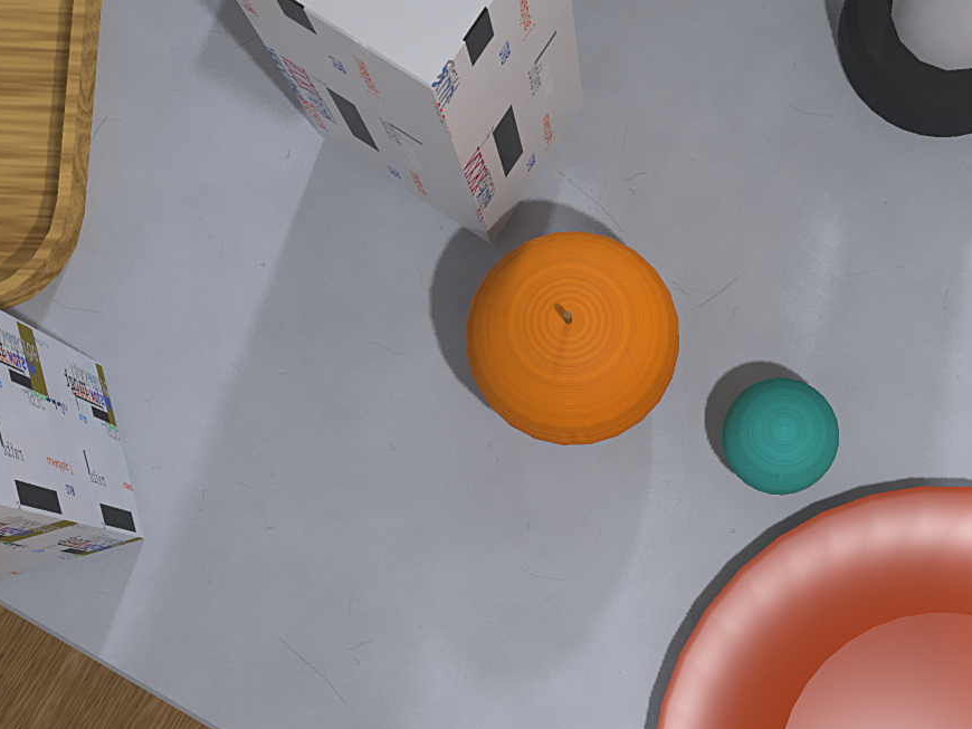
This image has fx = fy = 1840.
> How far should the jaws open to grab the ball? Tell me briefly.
The span of the ball from edge to edge is 42 millimetres.
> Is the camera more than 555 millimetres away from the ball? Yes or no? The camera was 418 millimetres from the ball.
No
